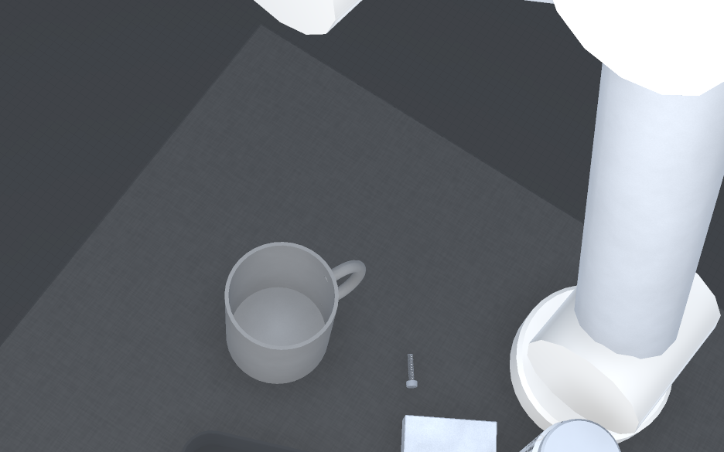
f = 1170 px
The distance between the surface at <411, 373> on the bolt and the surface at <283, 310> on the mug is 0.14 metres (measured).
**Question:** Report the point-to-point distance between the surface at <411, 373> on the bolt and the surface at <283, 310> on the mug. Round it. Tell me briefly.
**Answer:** From what you told me, 0.14 metres.

